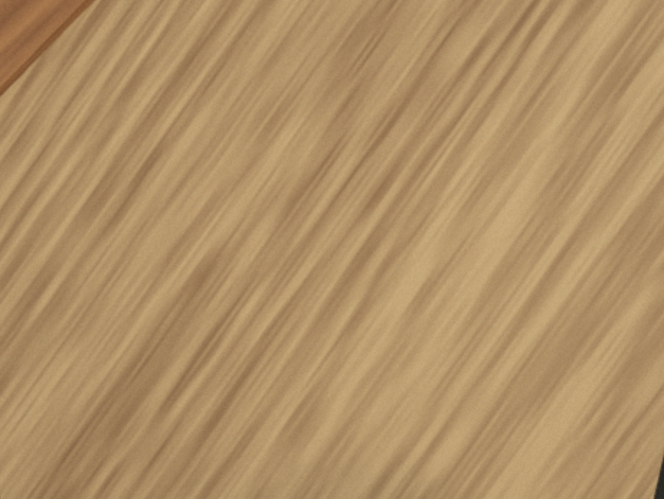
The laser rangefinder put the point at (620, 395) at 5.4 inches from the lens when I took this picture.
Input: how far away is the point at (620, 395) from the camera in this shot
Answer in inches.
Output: 5.4 inches
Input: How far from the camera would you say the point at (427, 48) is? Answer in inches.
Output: around 5.6 inches
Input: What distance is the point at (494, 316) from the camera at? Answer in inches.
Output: around 5.5 inches
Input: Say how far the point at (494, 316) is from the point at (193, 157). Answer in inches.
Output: around 1.9 inches
